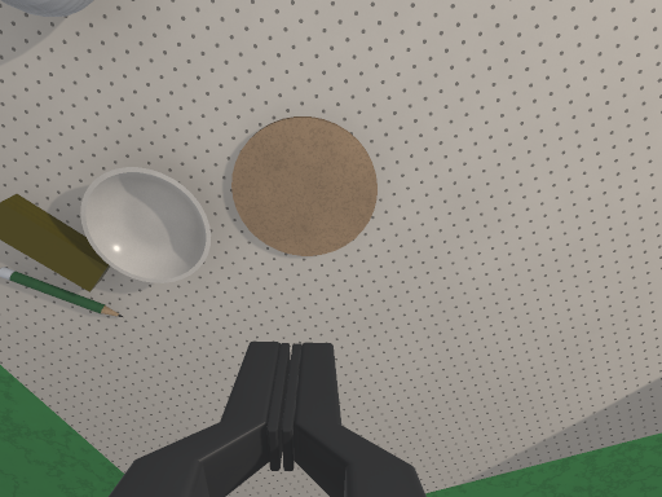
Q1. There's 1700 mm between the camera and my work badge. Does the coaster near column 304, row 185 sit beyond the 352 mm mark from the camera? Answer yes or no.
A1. no

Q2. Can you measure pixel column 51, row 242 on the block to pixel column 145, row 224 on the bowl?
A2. Around 60 mm, point to point.

